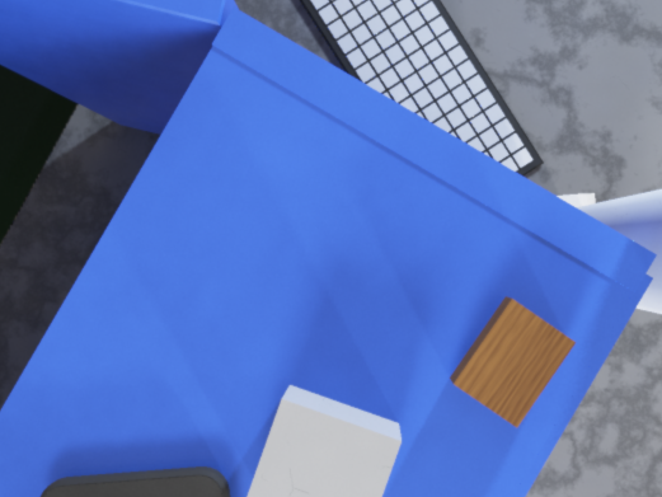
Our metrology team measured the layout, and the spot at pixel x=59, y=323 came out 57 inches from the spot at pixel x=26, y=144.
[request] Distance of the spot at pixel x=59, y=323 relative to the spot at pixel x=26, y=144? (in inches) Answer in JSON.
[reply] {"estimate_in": 57}
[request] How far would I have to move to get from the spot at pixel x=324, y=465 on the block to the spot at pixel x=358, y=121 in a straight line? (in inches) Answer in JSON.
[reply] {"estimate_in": 6.8}
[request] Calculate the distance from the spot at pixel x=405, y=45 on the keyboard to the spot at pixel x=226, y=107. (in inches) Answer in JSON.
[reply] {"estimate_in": 34.7}
